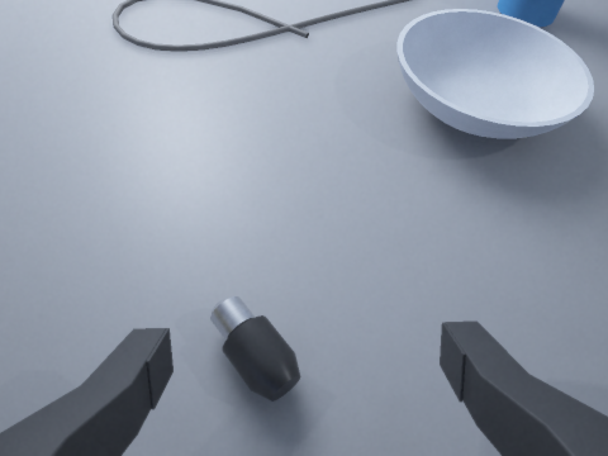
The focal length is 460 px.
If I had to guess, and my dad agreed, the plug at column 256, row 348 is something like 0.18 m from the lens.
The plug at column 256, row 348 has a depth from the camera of 0.149 m.
